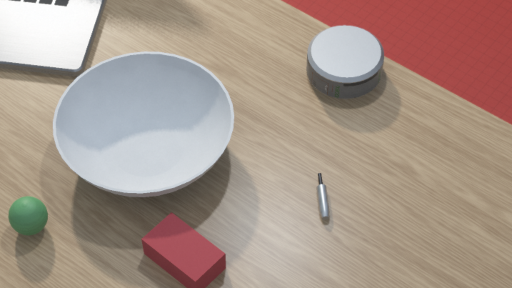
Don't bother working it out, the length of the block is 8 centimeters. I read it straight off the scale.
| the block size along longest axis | 8 centimeters |
